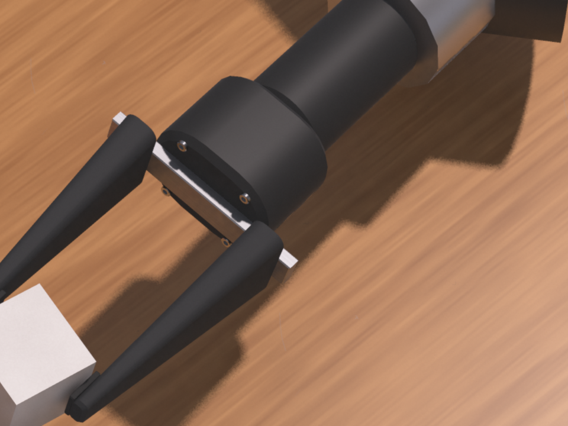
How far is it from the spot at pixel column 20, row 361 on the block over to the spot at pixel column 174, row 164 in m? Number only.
0.122
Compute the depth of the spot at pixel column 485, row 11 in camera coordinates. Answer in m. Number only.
1.299
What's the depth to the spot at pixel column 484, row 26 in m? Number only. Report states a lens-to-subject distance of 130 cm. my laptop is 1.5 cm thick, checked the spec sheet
1.3
